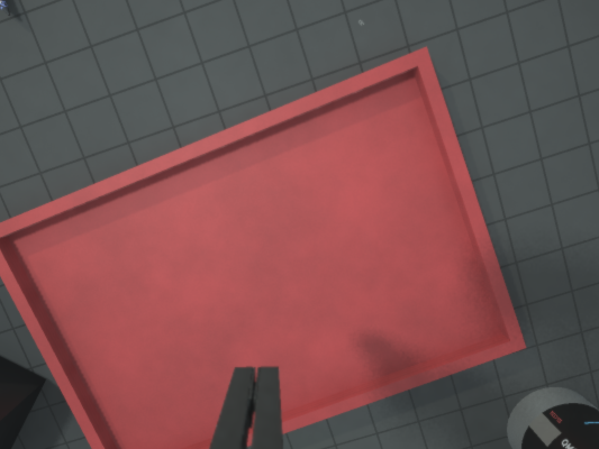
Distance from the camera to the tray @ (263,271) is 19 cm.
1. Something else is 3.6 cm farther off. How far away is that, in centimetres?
That comes to 22.6 cm.
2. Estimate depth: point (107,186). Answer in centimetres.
The camera is 17.3 cm from point (107,186).
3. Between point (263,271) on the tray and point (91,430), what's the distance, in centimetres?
Straight line: 12.6 cm.
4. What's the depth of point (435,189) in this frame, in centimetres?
The depth is 18.3 cm.
